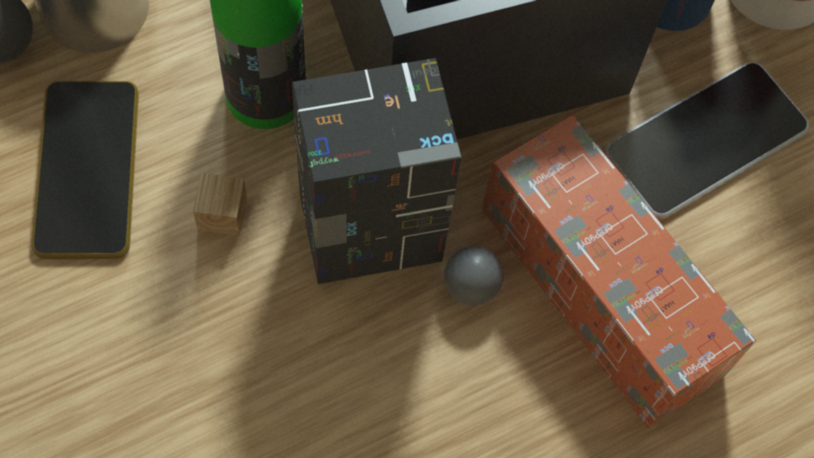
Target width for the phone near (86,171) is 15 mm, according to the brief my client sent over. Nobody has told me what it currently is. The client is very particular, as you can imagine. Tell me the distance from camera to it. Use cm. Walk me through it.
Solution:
Physical span ≈ 7.1 cm
Edge pixels: (38, 167), (133, 172)
Apparent span = √((133 − 38)² + (172 − 167)²) = 95 px
Focal length ≈ 1310 px
Distance from the camera = focal length × physical span / apparent span = 1310 × 7.1 / 95 = 97.9 cm
